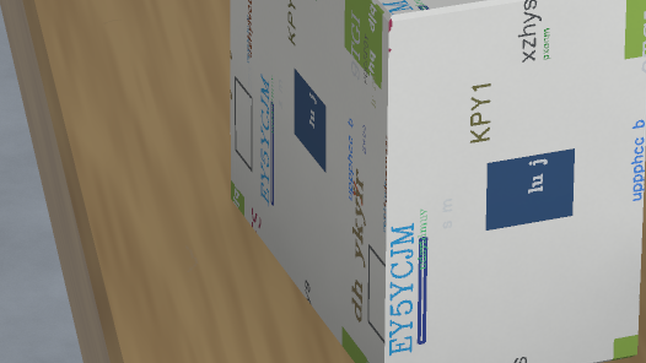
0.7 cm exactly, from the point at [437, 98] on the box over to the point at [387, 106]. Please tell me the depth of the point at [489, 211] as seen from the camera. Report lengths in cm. 63.5 cm
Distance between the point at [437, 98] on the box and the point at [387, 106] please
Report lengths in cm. 0.7 cm
